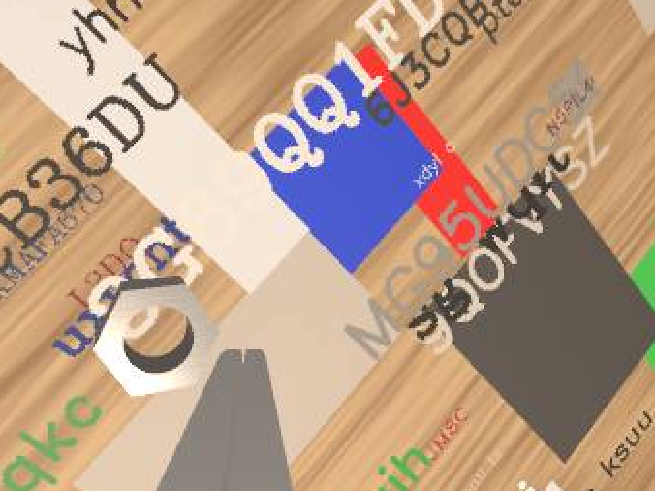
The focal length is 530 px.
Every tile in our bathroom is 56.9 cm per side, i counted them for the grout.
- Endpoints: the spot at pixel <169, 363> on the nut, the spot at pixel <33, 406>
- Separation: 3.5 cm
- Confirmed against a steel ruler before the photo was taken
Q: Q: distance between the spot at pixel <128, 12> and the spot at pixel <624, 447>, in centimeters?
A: 22.7
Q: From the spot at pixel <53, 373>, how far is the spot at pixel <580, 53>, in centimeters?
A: 18.9
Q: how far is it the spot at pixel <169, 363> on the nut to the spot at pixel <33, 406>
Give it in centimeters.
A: 3.5
